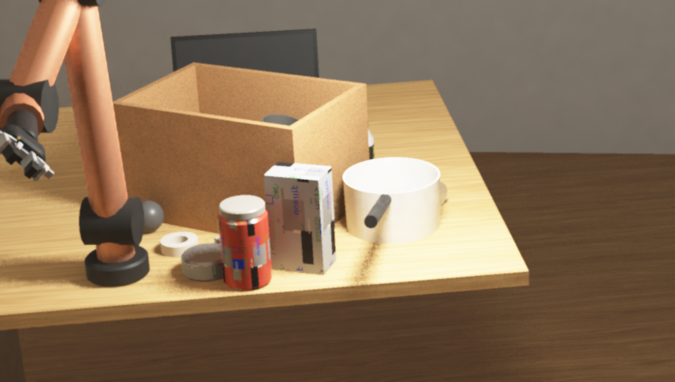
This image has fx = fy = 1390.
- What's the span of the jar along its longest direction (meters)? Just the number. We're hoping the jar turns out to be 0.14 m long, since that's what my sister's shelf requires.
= 0.15
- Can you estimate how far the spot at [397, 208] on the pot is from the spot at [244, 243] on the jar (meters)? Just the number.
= 0.3
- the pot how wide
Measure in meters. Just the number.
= 0.16
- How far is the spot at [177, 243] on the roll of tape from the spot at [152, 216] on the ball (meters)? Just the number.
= 0.1
